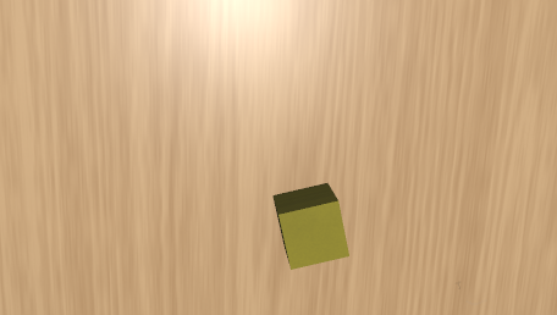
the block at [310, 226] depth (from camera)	0.223 m
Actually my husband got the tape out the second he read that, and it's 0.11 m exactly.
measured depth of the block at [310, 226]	0.11 m
